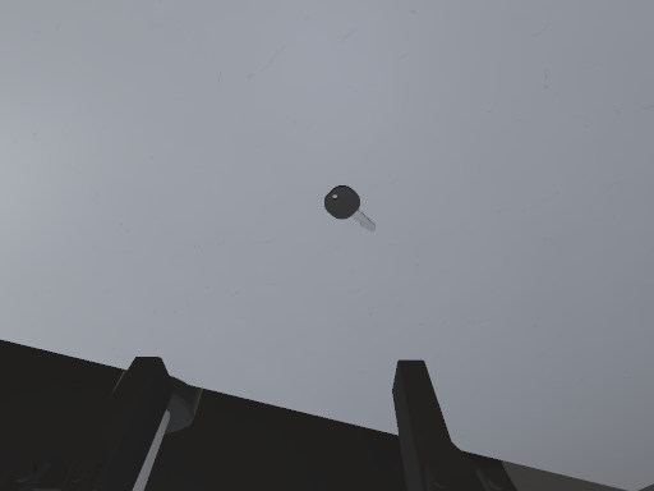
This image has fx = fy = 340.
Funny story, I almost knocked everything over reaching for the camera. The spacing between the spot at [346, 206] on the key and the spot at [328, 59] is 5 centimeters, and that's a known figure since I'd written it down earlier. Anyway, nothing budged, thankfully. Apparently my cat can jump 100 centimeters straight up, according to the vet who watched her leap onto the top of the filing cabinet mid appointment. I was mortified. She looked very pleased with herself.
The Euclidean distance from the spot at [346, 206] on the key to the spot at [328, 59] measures 5 centimeters.
